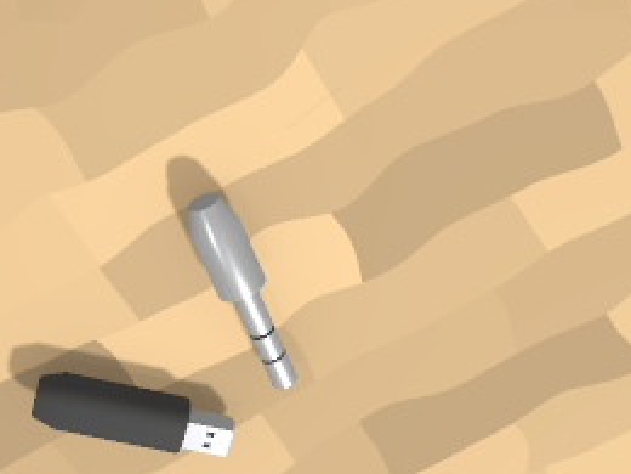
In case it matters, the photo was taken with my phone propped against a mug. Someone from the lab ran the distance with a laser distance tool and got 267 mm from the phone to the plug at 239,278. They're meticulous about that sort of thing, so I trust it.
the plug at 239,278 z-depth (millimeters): 267
